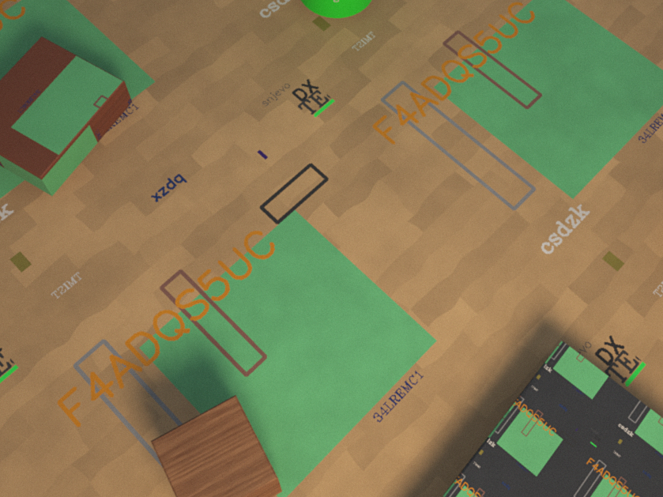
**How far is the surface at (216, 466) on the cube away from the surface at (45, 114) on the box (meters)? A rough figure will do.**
about 0.28 meters

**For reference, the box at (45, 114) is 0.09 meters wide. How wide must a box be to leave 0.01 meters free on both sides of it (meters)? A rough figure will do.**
0.11 meters

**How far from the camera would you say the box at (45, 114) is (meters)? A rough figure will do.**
about 0.57 meters

